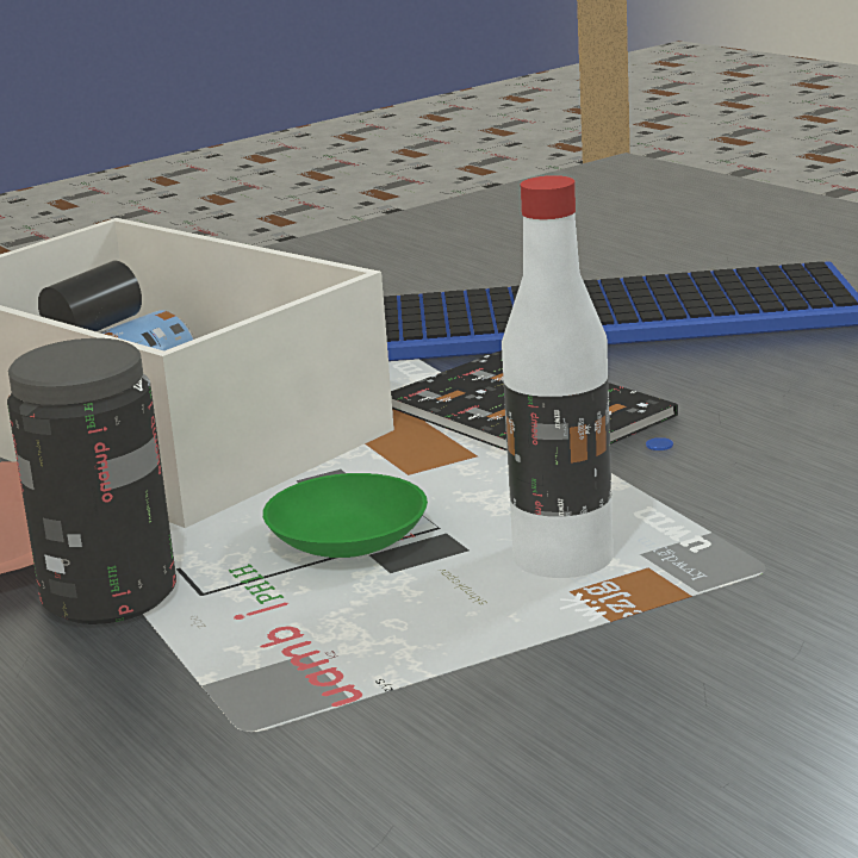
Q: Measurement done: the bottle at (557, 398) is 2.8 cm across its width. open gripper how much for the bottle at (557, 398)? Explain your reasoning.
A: Real size = 2.8 cm (your figure)
Answer: 2.8 cm
